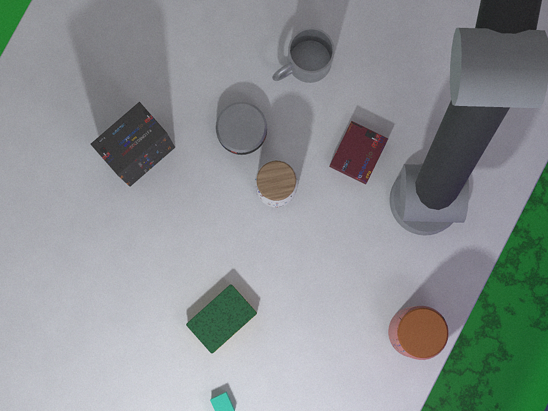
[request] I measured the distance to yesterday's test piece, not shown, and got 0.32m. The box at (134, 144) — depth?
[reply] Approx. 1.88m
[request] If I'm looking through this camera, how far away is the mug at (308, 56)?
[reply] Approx. 2.05m
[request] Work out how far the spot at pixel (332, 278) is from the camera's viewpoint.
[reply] Approx. 2.02m
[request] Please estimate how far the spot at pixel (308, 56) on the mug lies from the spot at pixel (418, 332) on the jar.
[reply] Approx. 0.51m
